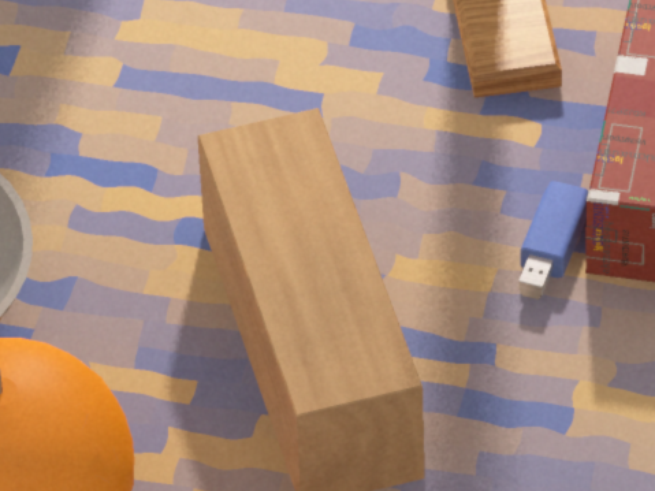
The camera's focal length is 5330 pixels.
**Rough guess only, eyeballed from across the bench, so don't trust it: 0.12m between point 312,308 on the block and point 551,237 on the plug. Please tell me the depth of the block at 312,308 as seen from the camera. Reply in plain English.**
The distance between the lens and the block at 312,308 is 1.68m.

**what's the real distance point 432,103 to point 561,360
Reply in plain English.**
Straight-line distance, point 432,103 to point 561,360: 0.12m.

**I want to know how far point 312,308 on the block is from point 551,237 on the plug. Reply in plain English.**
The 3D distance between point 312,308 on the block and point 551,237 on the plug comes to 0.1m.

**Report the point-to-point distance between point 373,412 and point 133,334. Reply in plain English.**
The segment joining point 373,412 and point 133,334 has a length of 0.11m.

